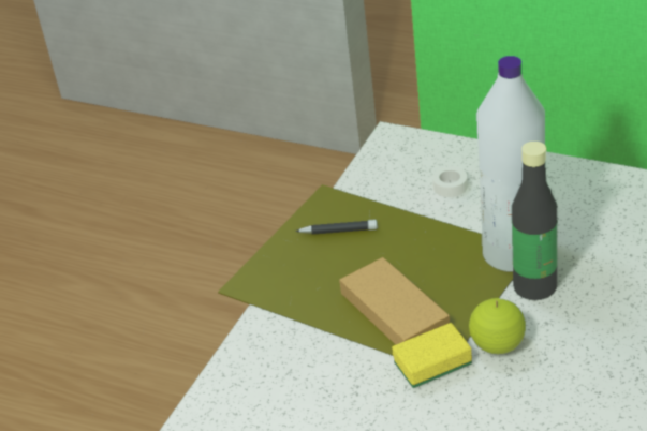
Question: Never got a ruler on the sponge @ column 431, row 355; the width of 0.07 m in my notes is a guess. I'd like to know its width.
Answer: About 0.06 m across.

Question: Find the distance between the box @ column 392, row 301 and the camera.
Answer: The camera is 1.75 m from the box @ column 392, row 301.

